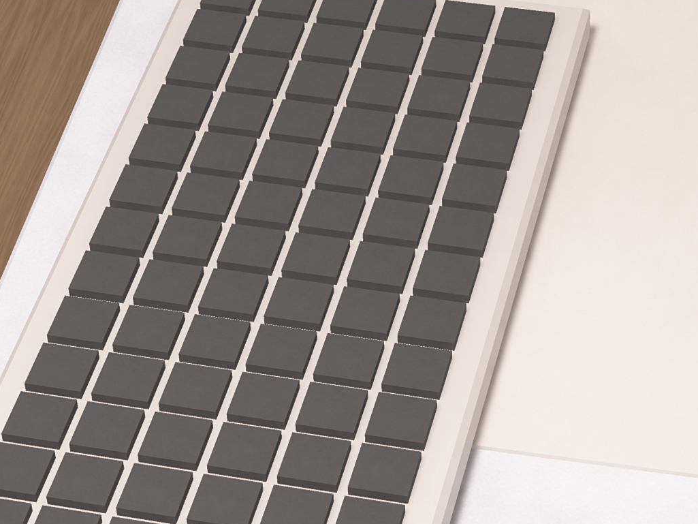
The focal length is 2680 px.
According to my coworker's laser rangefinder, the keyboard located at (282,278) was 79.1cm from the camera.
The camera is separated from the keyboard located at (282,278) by 79.1cm.
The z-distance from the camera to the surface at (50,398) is 75.9cm.
